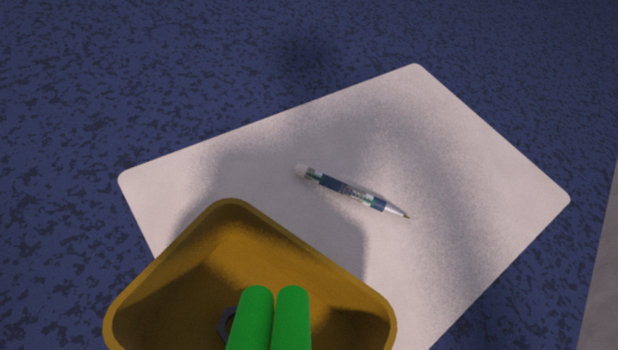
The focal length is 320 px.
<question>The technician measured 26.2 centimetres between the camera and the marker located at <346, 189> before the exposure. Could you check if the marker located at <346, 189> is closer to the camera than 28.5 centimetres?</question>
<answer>yes</answer>
